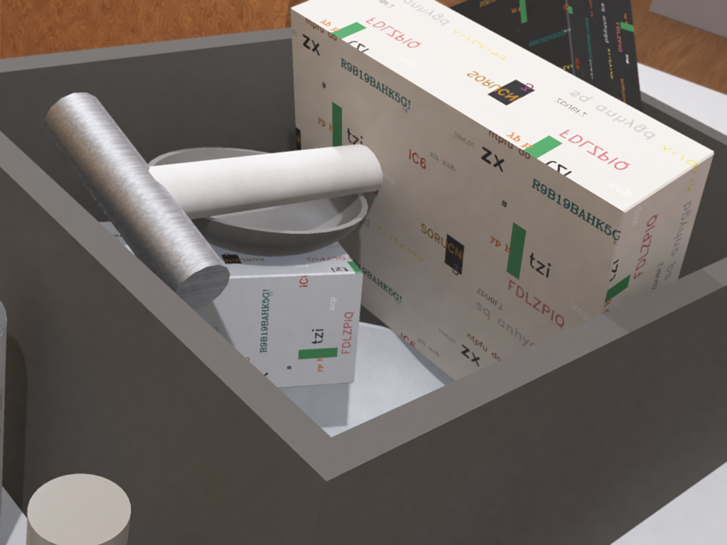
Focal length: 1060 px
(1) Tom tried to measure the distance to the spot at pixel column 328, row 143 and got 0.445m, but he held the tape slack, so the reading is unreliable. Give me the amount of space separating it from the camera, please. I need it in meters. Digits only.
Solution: 0.561
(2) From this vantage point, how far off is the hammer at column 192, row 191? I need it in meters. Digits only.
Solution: 0.452
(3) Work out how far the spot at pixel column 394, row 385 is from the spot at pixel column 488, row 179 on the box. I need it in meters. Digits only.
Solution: 0.171
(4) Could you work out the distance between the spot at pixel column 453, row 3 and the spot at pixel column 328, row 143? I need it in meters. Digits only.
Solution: 2.95
